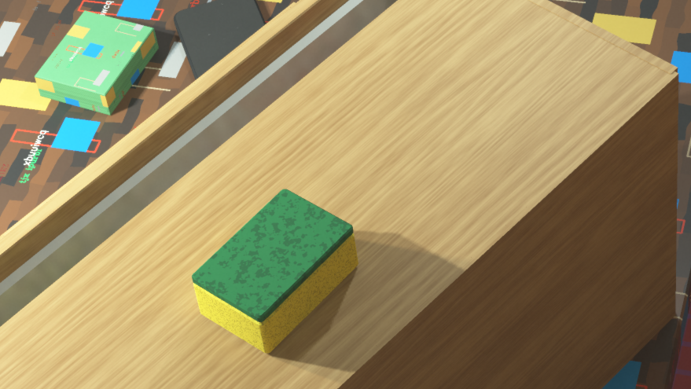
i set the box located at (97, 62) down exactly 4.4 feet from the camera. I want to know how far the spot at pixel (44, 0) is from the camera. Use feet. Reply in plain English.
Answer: 4.6 feet from the camera.
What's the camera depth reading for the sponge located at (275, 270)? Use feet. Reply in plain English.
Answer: 3.1 feet from the camera.
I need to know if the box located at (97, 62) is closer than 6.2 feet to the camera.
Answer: yep
